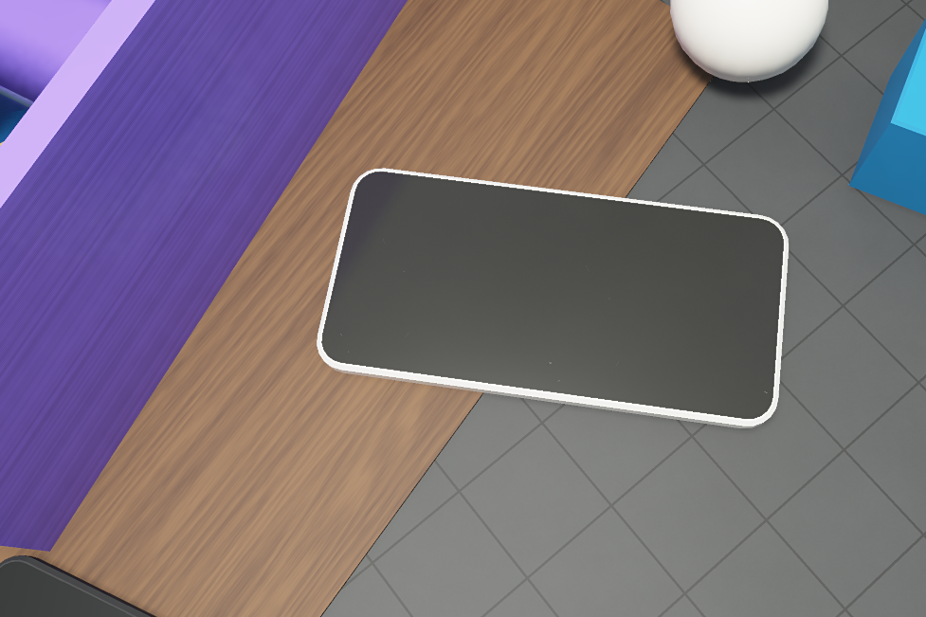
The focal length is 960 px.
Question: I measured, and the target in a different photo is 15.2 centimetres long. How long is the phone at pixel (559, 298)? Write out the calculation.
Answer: Distance from the camera ~ 33.8 cm
Edges: (332, 269), (782, 325)
Size in the image = sqrt((782 - 332)**2 + (325 - 269)**2) = 453 px
True size = distance from the camera * size in the image / focal length = 33.8 * 453 / 960 = 15.9 cm
